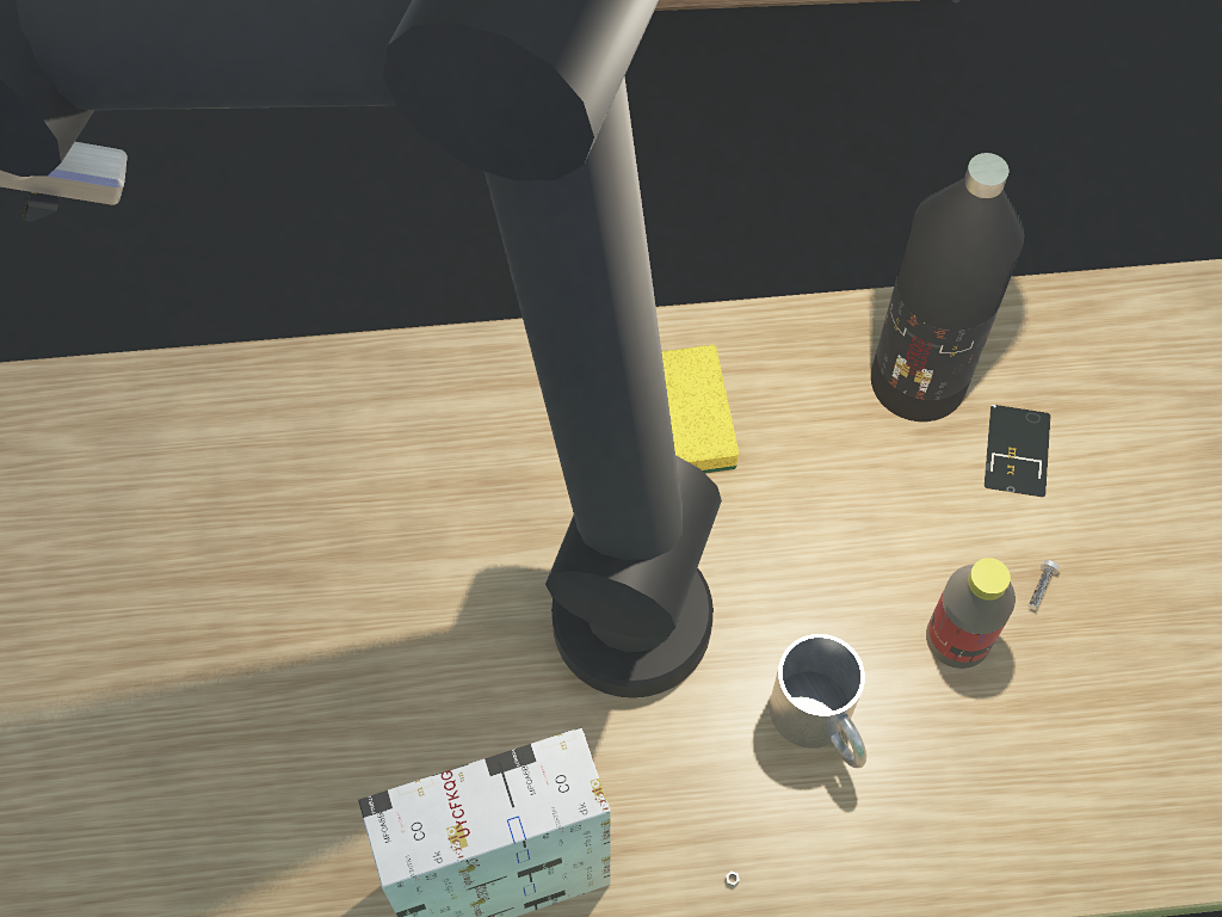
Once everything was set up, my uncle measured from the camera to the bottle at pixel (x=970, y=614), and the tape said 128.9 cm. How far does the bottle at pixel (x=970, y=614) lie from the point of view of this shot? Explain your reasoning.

Distance from the camera = 128.9 cm, as given
So the depth is 128.9 cm.
